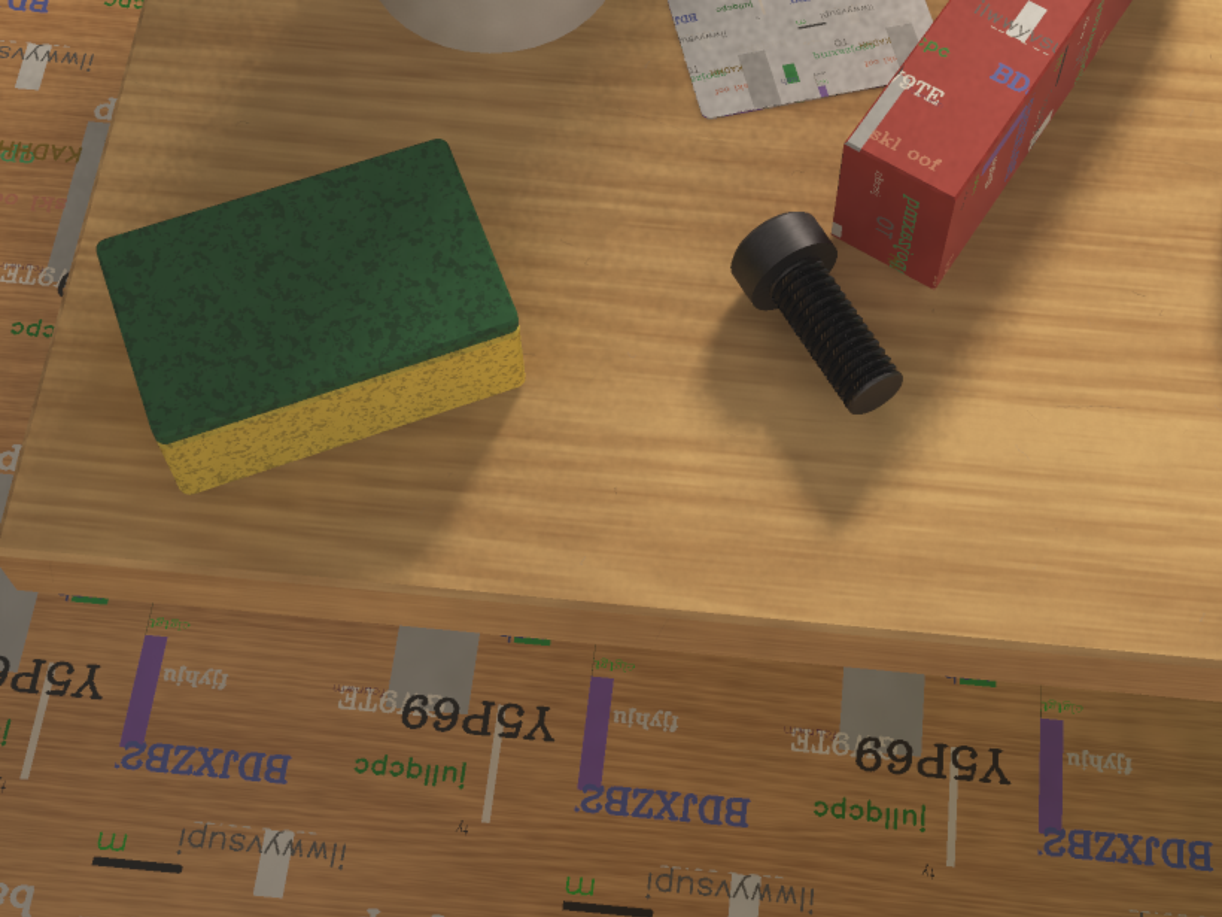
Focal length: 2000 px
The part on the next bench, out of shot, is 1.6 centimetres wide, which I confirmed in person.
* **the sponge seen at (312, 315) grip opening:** 10.8 centimetres.
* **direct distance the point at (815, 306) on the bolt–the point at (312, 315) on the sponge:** 14.9 centimetres.
